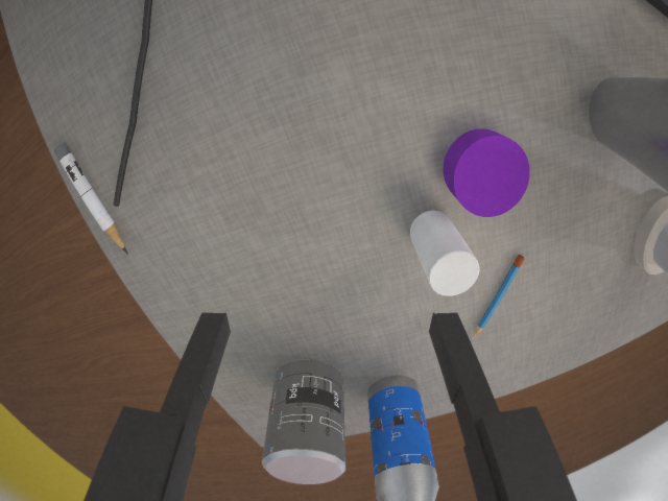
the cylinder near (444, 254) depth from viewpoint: 20.4 centimeters
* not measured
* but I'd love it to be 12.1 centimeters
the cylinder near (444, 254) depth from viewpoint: 20.4 centimeters
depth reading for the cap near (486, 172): 21.5 centimeters
